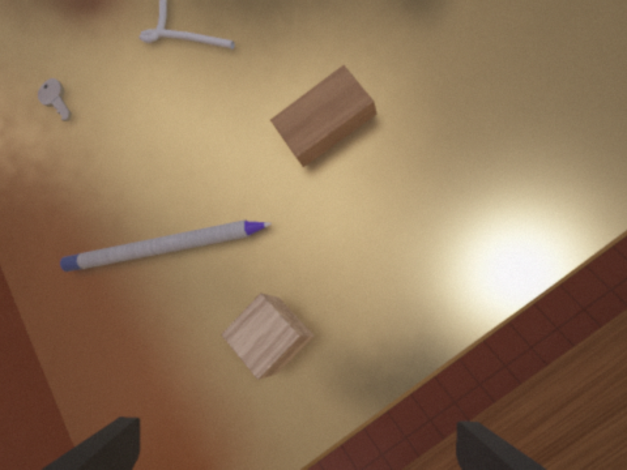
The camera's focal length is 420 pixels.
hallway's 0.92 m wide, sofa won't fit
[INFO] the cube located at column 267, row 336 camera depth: 0.2 m
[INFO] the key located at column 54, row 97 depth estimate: 0.3 m
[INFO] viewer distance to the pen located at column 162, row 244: 0.25 m
